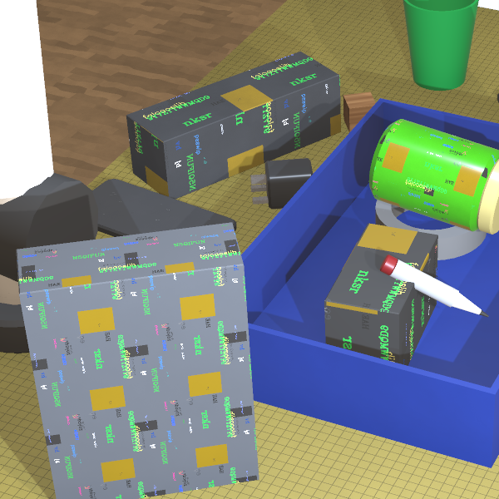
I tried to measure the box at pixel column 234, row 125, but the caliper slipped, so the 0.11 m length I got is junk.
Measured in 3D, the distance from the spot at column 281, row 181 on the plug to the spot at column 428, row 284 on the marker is 0.27 m.
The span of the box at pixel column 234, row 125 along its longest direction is 0.22 m.
